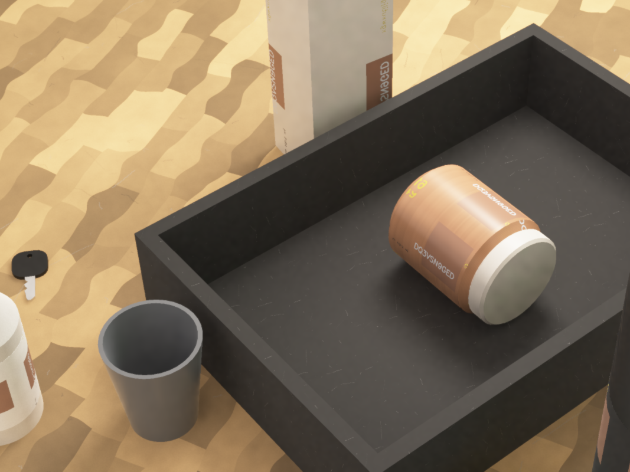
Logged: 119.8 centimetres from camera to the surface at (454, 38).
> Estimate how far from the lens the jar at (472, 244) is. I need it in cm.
90.8 centimetres
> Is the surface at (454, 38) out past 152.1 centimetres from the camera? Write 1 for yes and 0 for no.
0
